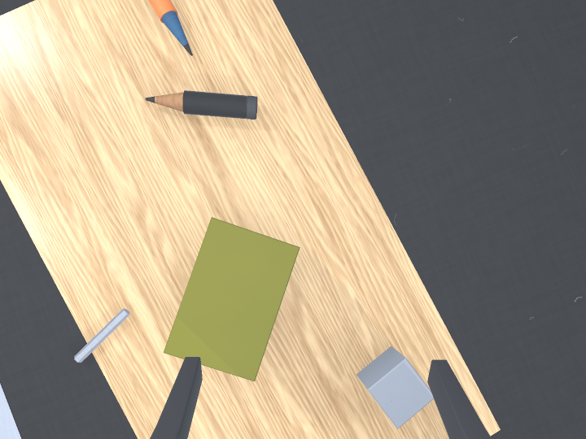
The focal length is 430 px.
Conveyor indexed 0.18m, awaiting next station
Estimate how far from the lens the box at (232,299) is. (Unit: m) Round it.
The camera is 0.3m from the box at (232,299).

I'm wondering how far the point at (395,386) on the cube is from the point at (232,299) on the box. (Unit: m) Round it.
0.14m

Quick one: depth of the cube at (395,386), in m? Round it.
It's about 0.32m away.

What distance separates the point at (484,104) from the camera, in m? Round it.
The point at (484,104) sits about 0.38m away.

